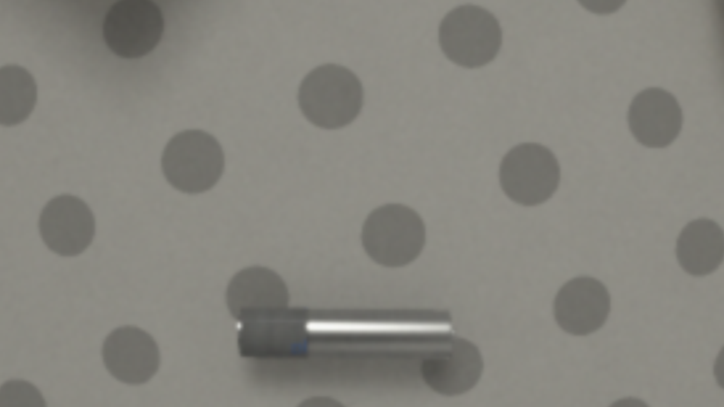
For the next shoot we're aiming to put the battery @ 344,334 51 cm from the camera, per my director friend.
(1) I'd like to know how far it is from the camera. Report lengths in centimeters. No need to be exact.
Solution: Around 15 cm.
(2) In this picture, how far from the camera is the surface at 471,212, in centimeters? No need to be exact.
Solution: Around 16 cm.
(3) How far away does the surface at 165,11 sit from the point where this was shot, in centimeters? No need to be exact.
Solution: Around 15 cm.
